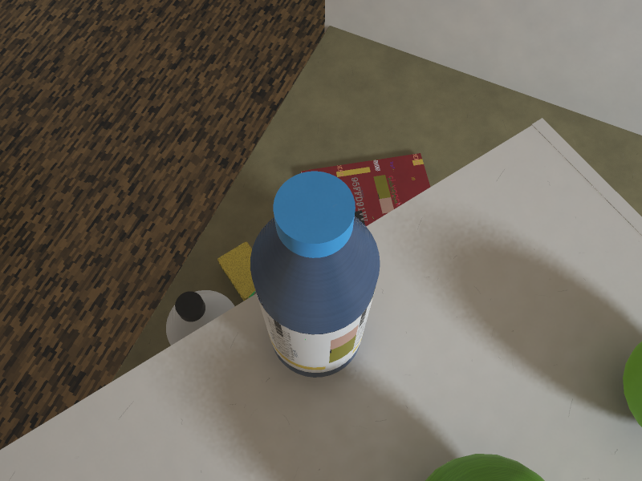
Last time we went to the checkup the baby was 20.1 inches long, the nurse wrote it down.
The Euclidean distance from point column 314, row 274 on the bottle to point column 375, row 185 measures 31.6 inches.
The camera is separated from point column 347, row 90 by 44.1 inches.
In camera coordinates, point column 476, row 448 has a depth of 13.1 inches.
